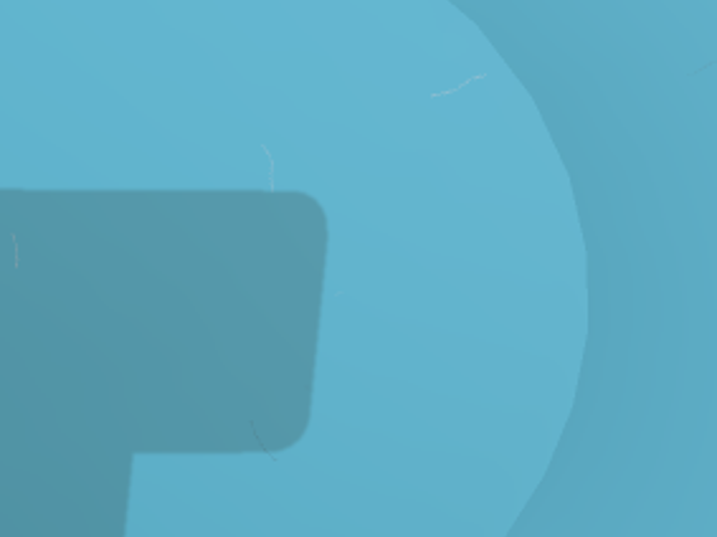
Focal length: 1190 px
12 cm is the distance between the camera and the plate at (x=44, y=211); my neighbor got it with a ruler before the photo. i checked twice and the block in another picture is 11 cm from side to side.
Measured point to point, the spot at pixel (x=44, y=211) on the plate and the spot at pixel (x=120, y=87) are 1.6 cm apart.
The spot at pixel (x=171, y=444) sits 13.9 cm from the camera.
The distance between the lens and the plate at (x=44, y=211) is 12 cm.
